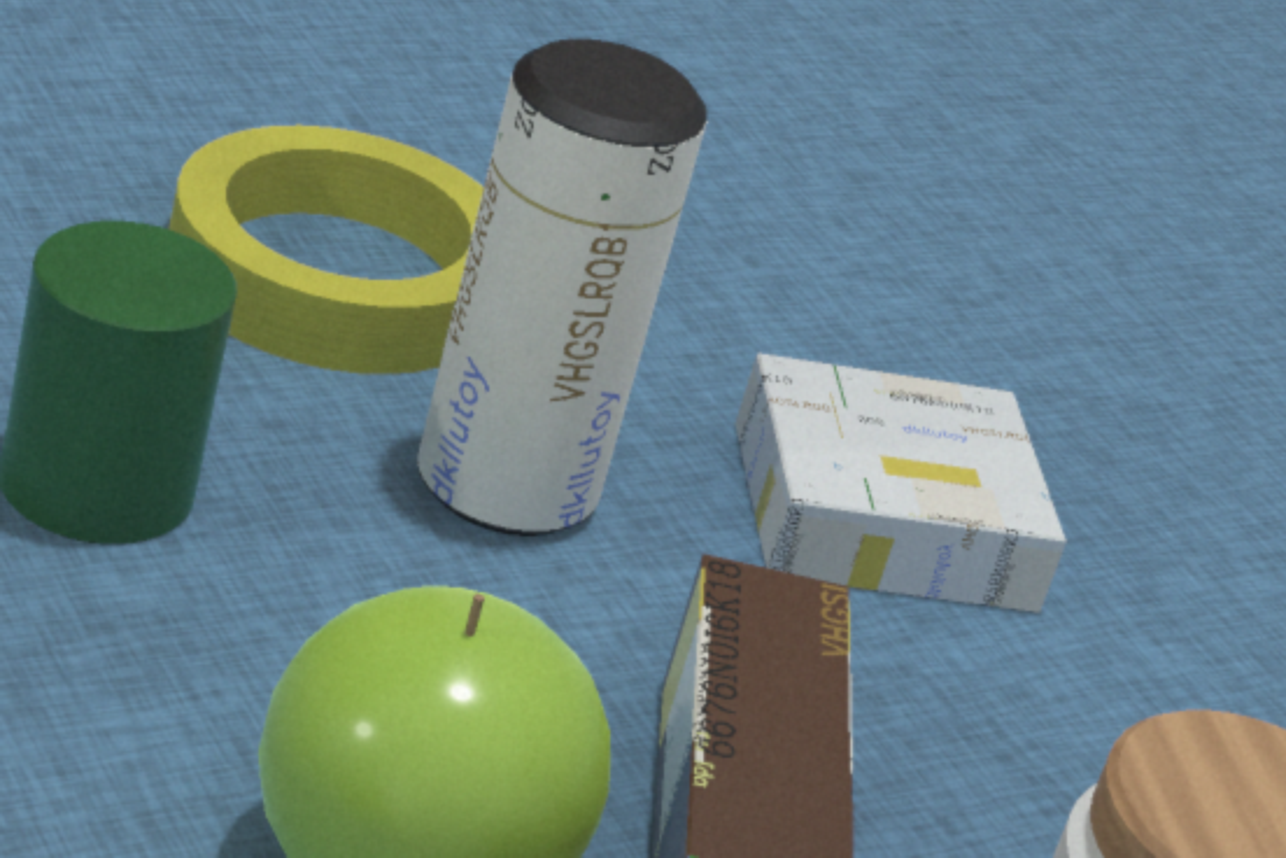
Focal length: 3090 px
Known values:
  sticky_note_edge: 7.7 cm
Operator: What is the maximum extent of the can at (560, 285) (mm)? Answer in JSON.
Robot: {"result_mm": 140}
